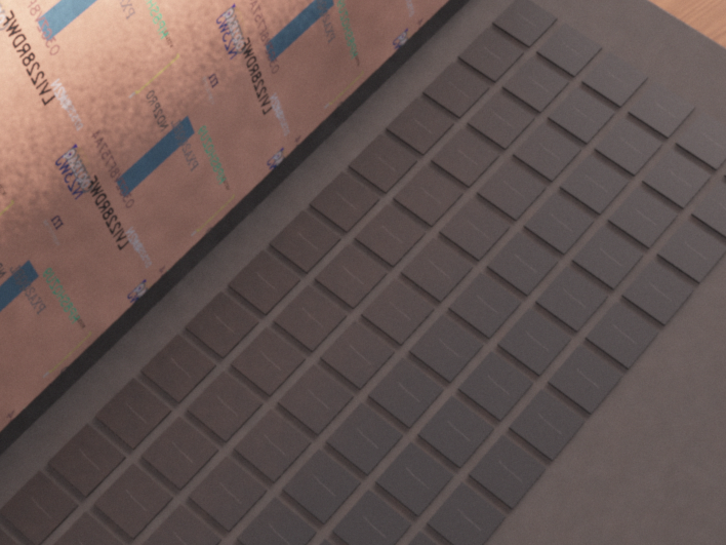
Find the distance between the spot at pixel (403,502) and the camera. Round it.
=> About 40 centimetres.
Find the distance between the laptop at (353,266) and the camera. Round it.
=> 44 centimetres from the camera.
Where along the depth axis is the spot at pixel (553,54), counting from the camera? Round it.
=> Estimated at 48 centimetres.
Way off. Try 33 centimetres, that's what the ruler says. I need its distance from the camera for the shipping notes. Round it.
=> It's 33 centimetres, as stated.
